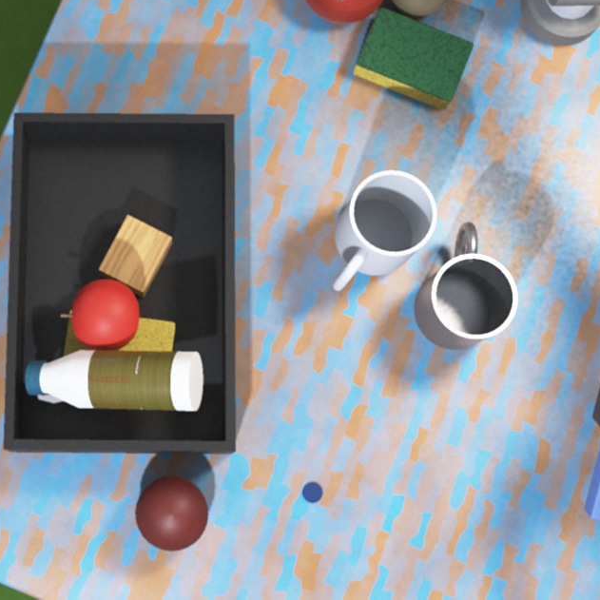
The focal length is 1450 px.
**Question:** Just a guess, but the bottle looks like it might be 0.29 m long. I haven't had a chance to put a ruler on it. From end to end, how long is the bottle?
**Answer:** Roughly 0.16 m

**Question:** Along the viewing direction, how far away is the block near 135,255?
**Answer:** Roughly 1.32 m

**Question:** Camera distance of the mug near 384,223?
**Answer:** Roughly 1.36 m

